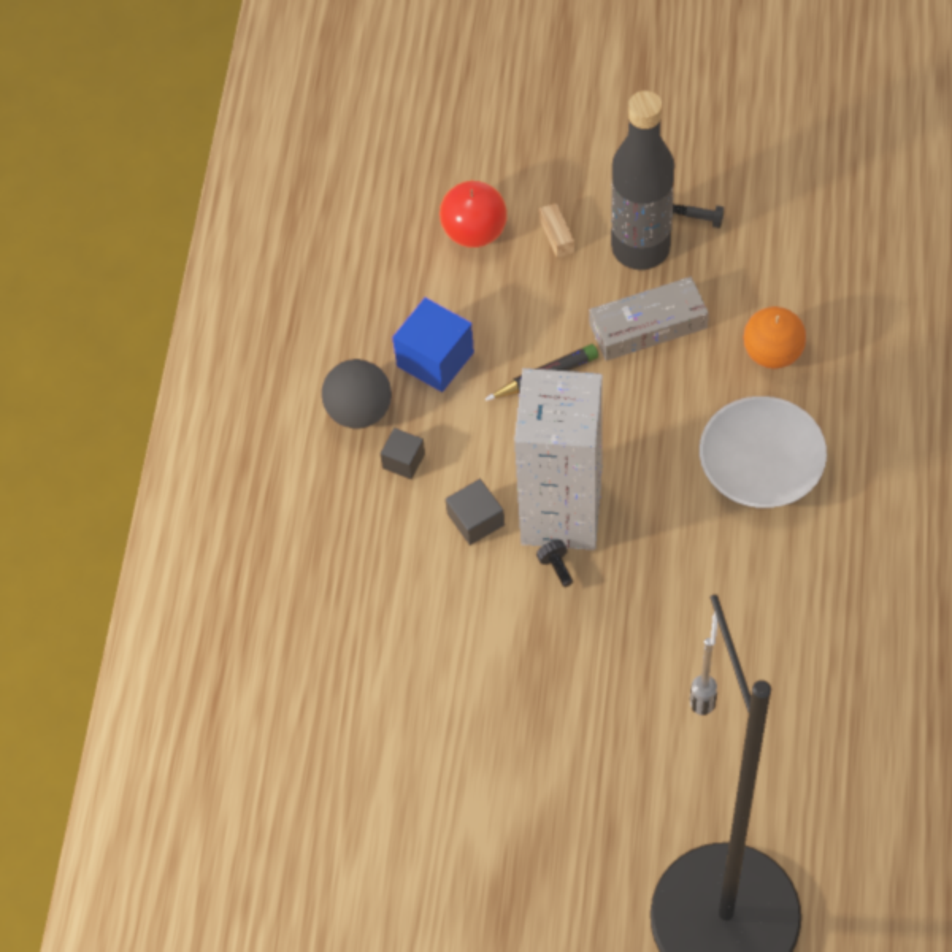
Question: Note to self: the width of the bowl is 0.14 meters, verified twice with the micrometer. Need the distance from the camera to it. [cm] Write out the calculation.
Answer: Physical size ~ 14.0 cm (your figure)
Opposite edges: (700, 452), (825, 452)
Apparent size = 825 - 700 = 125 px
Focal length ~ 2340 px
Distance from the camera = focal length * physical size / apparent size = 2340 * 14.0 / 125 = 262.1 cm
